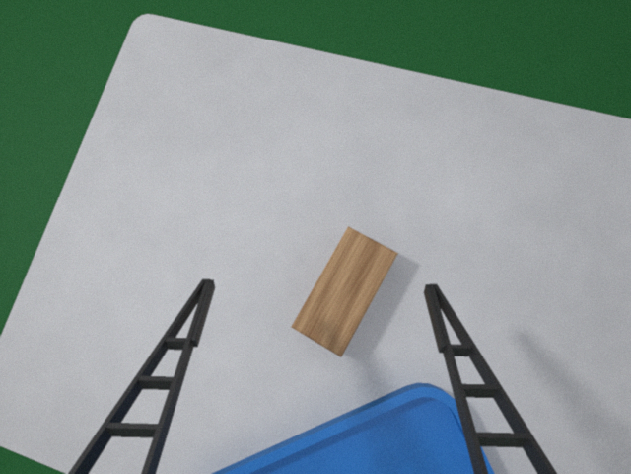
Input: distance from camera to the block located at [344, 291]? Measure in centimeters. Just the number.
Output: 21.1
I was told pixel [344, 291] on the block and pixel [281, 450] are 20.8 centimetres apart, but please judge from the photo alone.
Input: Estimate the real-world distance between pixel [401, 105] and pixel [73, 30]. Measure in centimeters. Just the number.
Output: 23.3
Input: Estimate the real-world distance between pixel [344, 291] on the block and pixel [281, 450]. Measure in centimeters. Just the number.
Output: 8.6
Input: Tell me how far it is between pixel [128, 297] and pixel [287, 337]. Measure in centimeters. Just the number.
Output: 9.8
